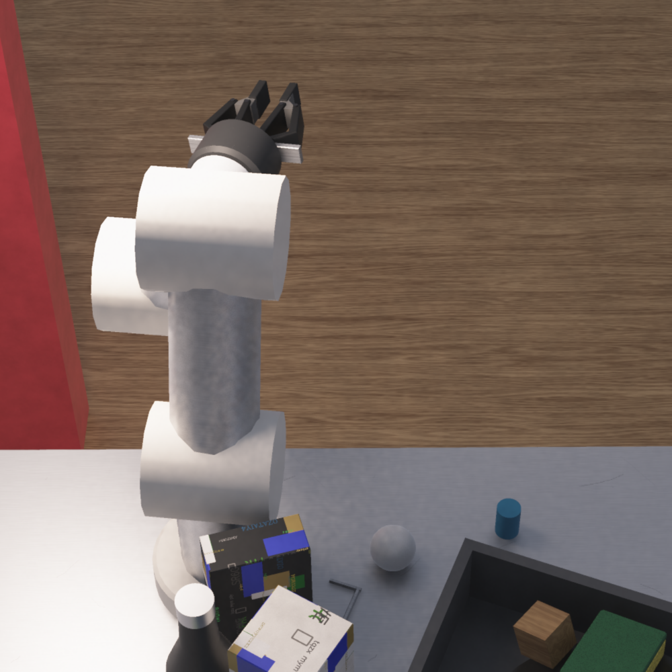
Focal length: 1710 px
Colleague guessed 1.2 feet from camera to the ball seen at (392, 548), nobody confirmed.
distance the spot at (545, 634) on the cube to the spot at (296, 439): 4.5 feet
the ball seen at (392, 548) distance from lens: 5.1 feet
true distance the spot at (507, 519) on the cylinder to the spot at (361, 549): 0.5 feet
